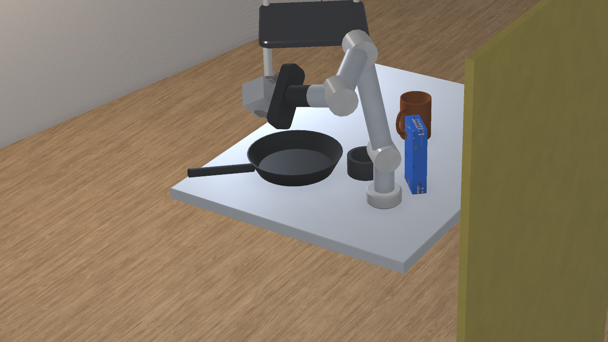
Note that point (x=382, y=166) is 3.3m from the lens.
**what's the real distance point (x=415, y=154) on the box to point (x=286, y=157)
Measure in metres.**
Approx. 0.42m

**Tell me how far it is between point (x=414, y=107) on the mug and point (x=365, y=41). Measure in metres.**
Approx. 0.55m

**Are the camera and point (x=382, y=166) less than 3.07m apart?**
No

